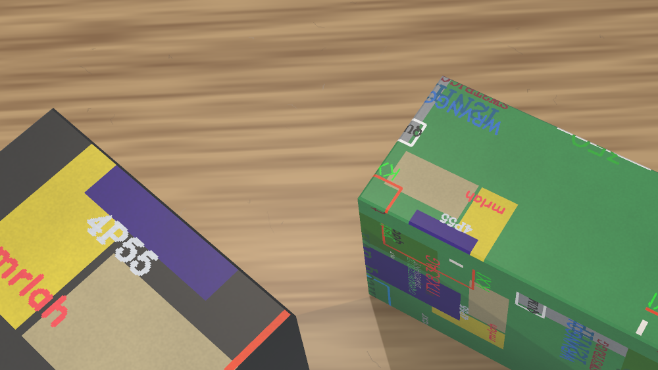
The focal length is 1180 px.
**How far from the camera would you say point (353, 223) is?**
47 centimetres

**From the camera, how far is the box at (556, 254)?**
37.2 centimetres

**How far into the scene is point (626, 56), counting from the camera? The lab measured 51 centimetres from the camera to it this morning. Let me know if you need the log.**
51 centimetres

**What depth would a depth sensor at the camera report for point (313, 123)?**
50.5 centimetres

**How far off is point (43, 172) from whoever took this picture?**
30.6 centimetres

